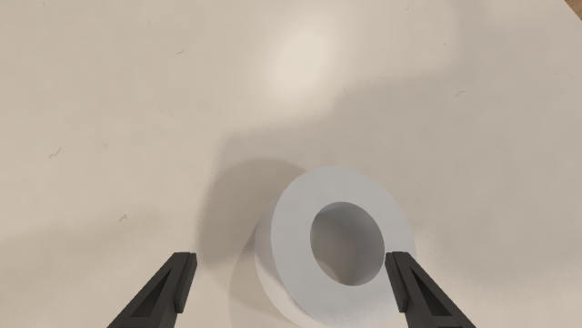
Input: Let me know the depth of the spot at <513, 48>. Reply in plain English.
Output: 0.292 m.
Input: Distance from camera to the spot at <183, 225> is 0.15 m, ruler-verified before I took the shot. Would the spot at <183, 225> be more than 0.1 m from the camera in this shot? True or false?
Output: true
